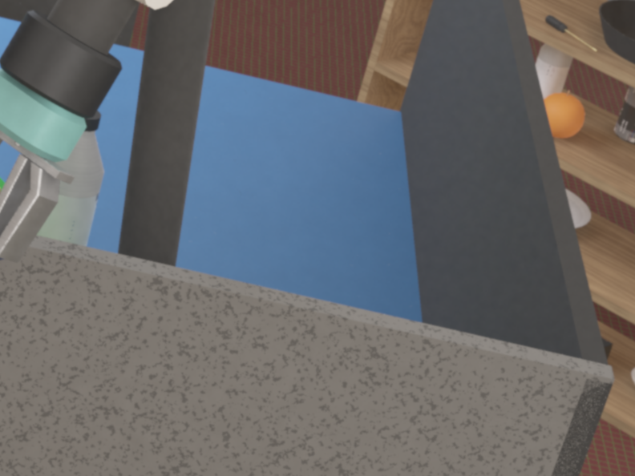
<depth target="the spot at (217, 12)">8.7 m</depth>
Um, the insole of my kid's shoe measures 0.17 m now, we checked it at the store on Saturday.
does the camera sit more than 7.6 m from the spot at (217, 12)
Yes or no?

Yes.

